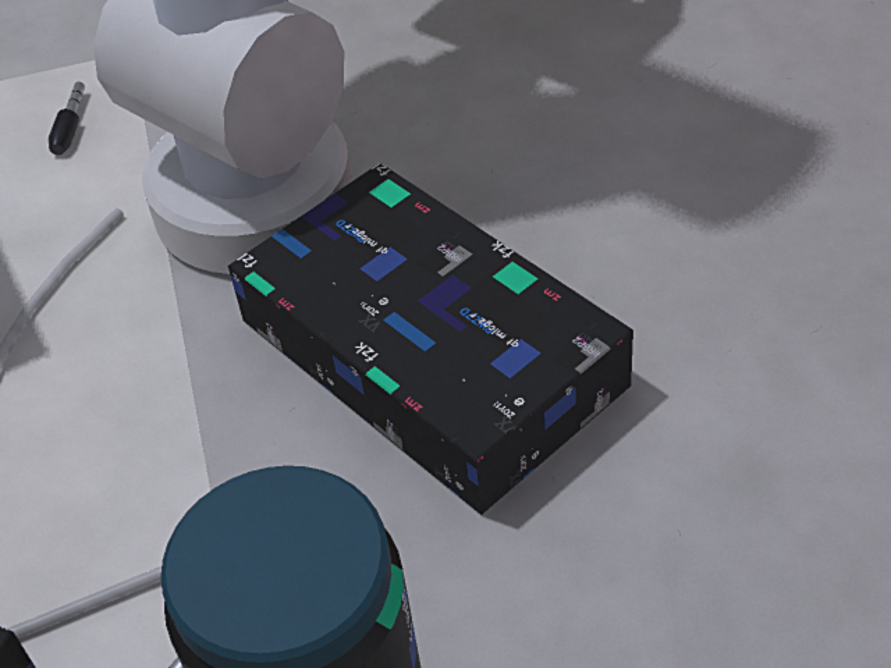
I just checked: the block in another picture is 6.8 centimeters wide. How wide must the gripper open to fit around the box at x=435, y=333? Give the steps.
Depth ≈ 62.6 cm
Endpoints: (357, 414), (498, 241)
Size in the image = √((498 - 357)² + (414 - 241)²) = 223 px
Focal length ≈ 1350 px
True size = depth · size in the image / focal length = 62.6 · 223 / 1350 = 10.3 cm
